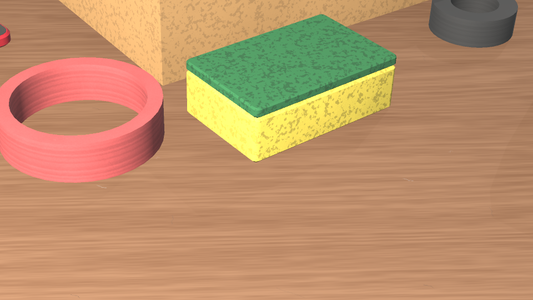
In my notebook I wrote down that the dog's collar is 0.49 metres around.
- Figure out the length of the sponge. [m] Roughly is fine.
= 0.12
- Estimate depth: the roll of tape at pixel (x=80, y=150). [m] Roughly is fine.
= 0.5
